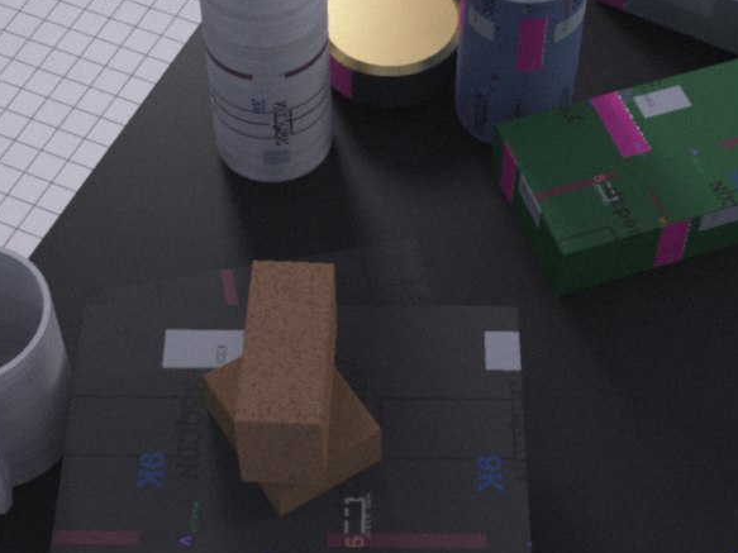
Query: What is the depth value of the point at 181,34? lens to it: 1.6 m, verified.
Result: 1.6 m
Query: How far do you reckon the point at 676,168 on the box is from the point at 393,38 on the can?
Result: About 0.142 m
